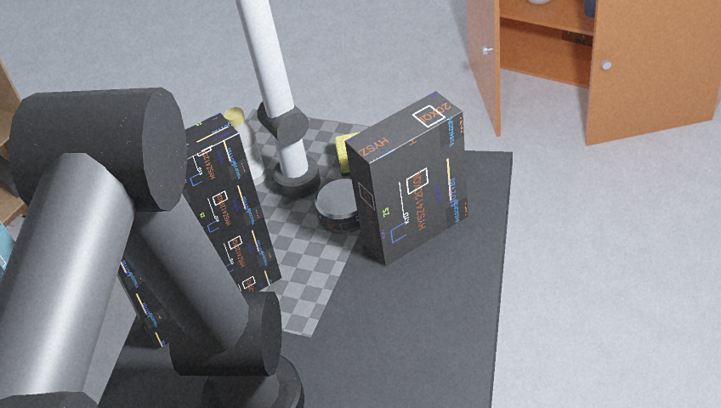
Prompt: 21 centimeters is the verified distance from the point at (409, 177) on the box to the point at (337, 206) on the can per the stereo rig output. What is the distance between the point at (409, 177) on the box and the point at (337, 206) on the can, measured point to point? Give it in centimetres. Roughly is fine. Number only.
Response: 21

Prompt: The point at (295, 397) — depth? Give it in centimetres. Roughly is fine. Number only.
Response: 135

